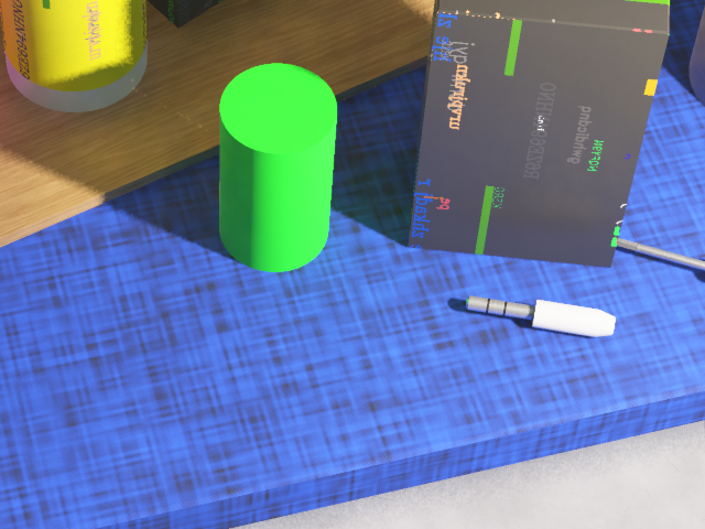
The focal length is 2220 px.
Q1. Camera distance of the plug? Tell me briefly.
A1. The distance between the lens and the plug is 96.5 centimeters.

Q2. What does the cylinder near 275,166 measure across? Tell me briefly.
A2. The true width of the cylinder near 275,166 is 4.8 centimeters.

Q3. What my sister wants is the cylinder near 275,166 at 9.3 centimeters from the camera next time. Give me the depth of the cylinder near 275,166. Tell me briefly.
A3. The cylinder near 275,166 has a depth from the camera of 93 centimeters.

